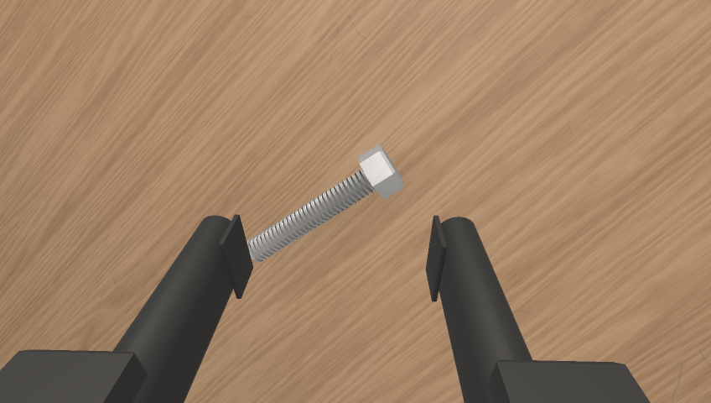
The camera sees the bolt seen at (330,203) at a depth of 186 millimetres.
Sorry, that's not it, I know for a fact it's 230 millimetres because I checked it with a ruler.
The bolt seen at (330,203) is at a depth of 230 millimetres.
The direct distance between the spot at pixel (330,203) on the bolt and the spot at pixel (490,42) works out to 157 millimetres.
